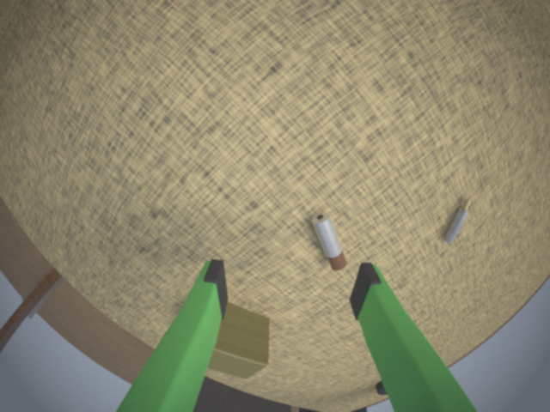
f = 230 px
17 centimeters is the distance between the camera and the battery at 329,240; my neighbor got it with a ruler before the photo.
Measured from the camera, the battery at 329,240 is 17 centimeters away.
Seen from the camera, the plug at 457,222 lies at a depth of 17 centimeters.
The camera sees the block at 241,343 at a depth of 18 centimeters.
